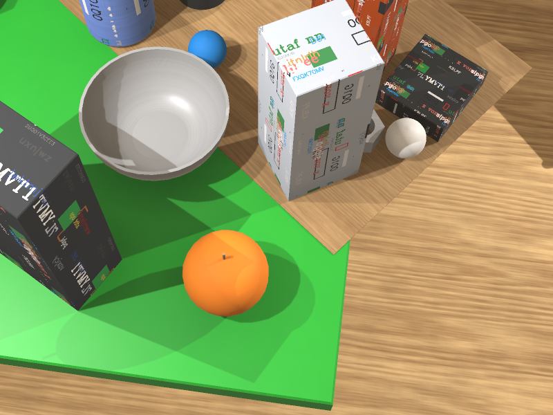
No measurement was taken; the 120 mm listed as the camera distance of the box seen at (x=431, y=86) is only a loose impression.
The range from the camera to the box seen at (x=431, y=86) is 811 mm.
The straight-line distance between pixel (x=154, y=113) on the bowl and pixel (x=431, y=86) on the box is 281 mm.
